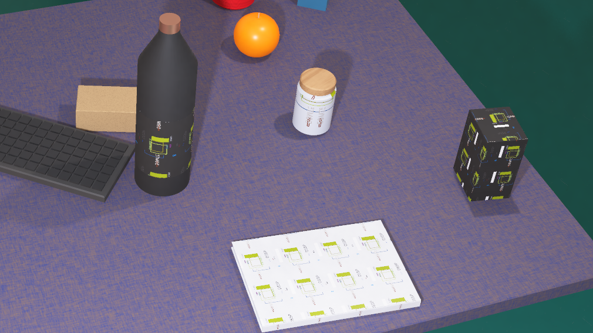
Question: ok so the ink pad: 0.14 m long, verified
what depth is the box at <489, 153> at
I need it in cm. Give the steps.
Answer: True span ≈ 15.3 cm
Edges: (477, 201), (503, 107)
Apparent span = √((503 − 477)² + (201 − 107)²) = 98 px
Focal length ≈ 1160 px
Distance = focal length × true span ÷ apparent span = 1160 × 15.3 ÷ 98 = 181.1 cm
